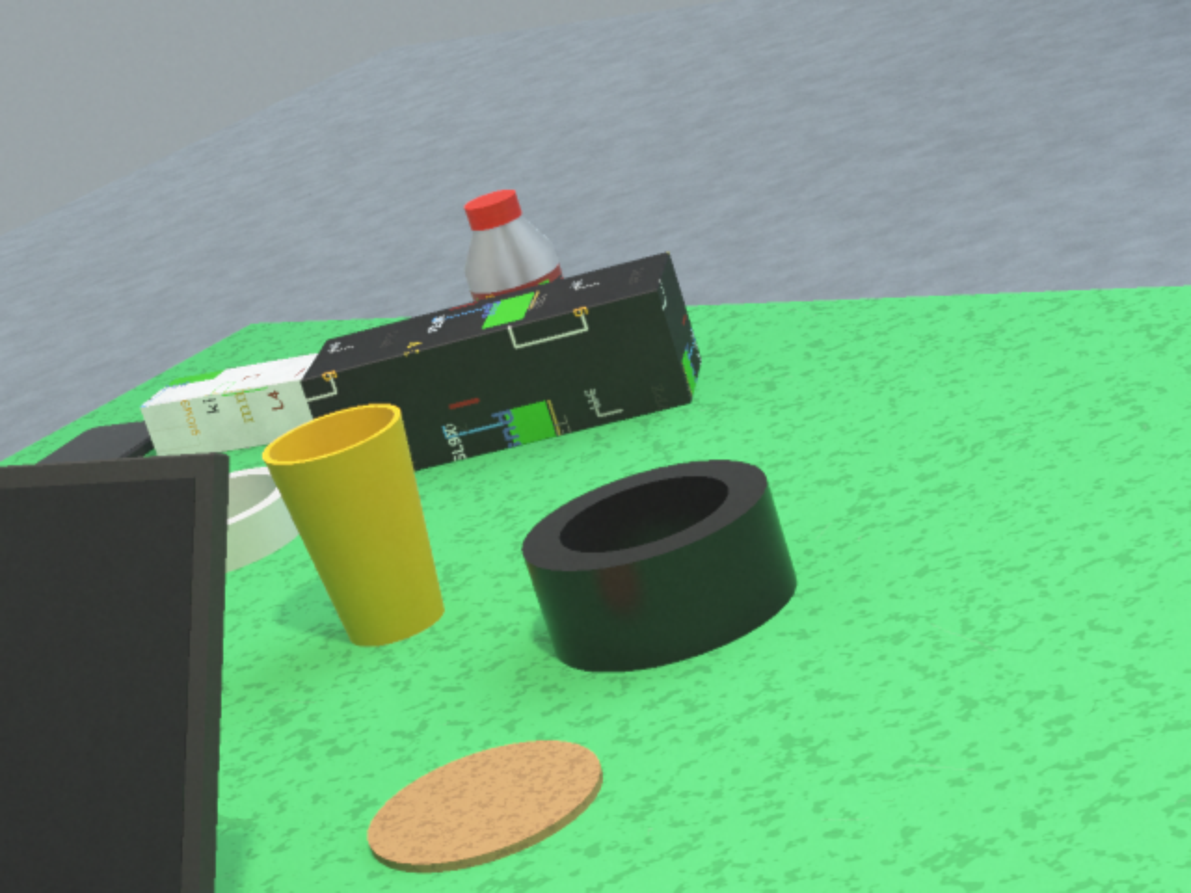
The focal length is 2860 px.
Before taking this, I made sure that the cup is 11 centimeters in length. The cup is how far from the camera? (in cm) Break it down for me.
Real size = 11.0 cm, as given
Opposite edges: (323, 417), (422, 629)
Size in pixels = √((422 - 323)² + (629 - 417)²) = 234 px
Distance from the camera = focal length × real size / size in pixels = 2860 × 11.0 / 234 = 134.4 cm
